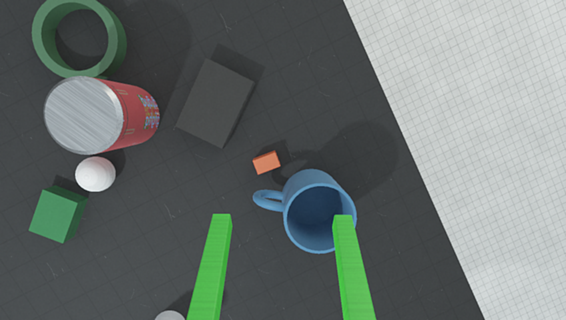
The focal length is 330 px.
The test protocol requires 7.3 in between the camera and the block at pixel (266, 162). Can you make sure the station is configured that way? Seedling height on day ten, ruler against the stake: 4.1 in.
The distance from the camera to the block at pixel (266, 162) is 16 in.
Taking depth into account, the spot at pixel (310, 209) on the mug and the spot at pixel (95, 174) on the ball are 10.4 in apart.
